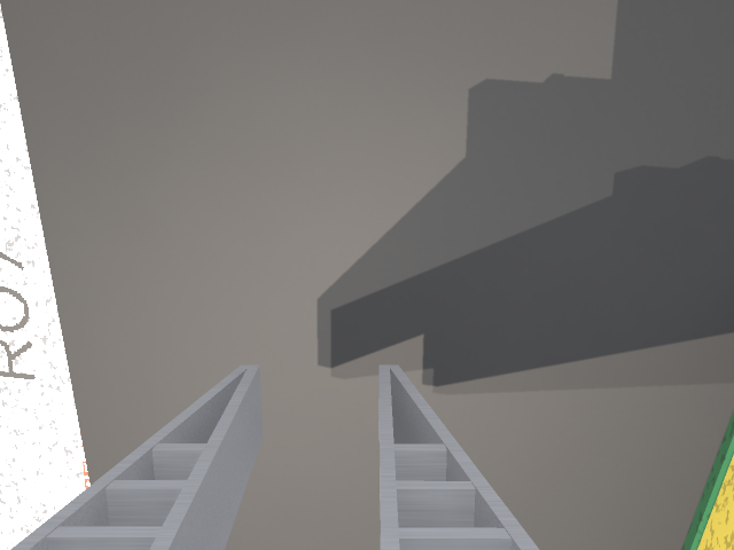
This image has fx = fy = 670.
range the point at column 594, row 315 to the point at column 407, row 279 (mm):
35
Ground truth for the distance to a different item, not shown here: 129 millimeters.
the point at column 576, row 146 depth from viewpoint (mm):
115
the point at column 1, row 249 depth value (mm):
155
